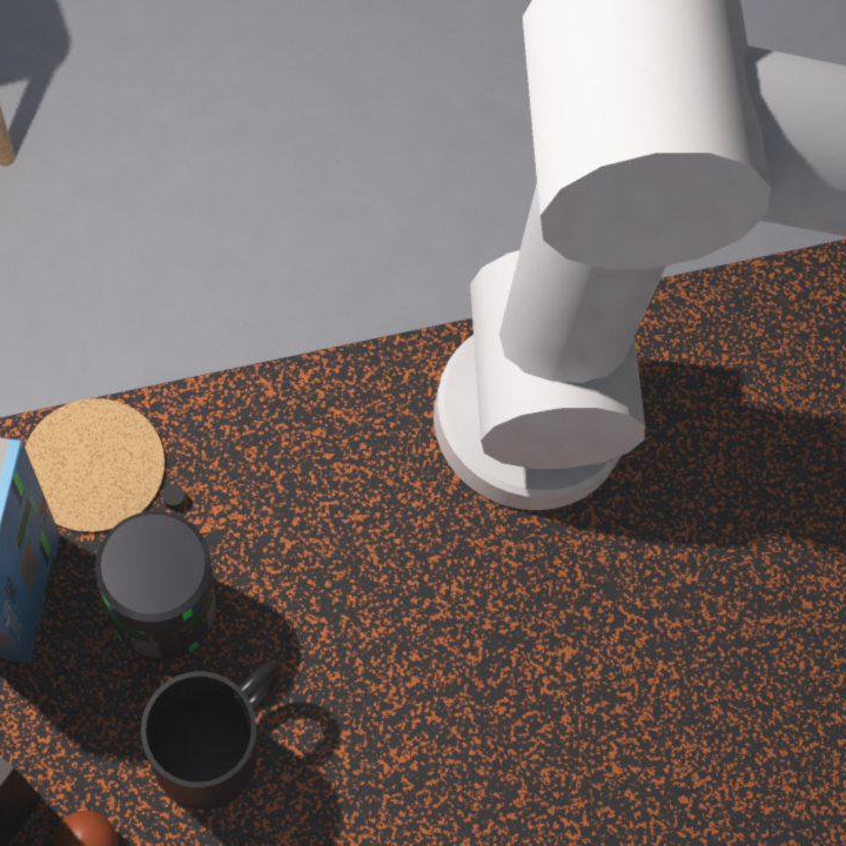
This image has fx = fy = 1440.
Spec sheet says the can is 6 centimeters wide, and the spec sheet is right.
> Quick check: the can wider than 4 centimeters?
Yes.
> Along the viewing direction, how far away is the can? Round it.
78 centimeters.
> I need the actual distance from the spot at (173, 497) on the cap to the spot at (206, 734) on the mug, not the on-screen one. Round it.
I get 15 centimeters.
